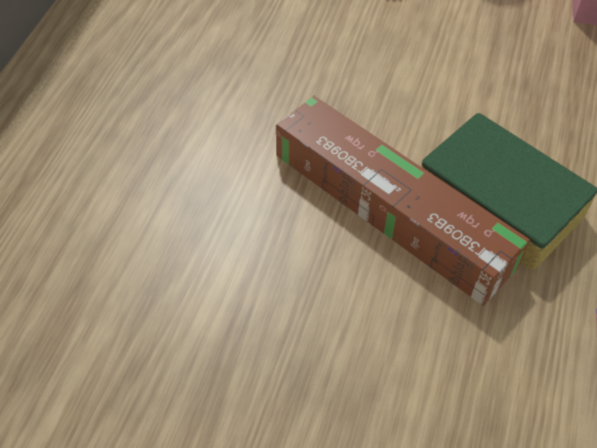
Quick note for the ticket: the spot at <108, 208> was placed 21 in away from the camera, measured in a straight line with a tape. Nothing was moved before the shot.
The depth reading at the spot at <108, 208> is 21 in.
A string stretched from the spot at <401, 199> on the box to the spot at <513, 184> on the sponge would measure 3 in.
